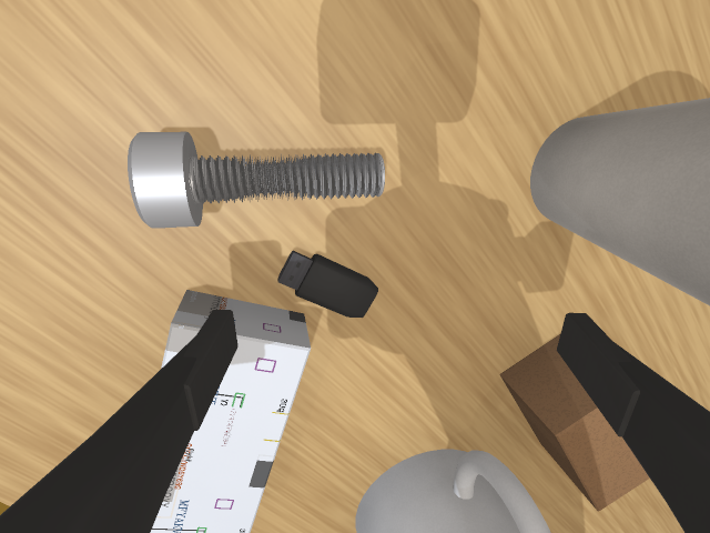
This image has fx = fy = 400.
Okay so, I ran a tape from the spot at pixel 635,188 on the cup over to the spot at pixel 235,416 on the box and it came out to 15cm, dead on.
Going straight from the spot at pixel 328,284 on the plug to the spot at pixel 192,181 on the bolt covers 6cm.
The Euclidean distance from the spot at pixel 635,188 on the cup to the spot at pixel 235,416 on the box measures 15cm.
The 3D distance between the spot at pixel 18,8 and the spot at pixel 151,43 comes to 4cm.
